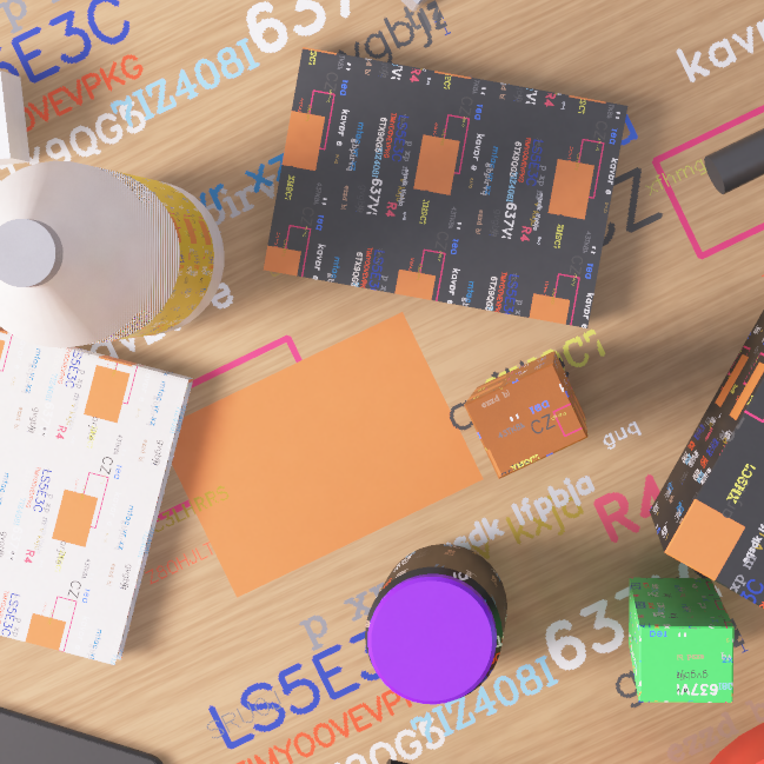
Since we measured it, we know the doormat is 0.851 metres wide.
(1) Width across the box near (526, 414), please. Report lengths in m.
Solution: 0.052
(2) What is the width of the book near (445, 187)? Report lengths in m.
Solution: 0.126
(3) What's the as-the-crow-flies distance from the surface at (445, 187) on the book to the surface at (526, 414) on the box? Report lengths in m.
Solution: 0.205
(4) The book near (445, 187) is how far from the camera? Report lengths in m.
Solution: 1.316
